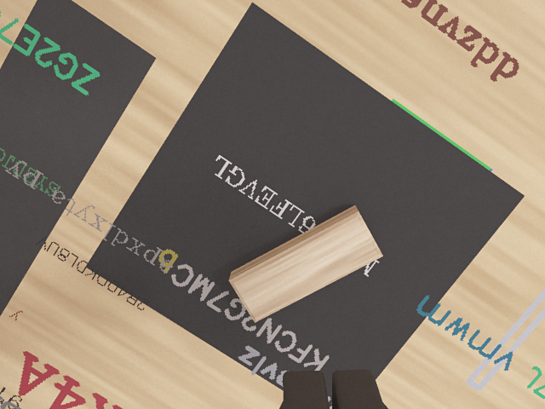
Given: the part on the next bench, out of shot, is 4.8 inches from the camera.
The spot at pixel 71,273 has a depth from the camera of 8 inches.
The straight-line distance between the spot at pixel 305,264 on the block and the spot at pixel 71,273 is 3.5 inches.
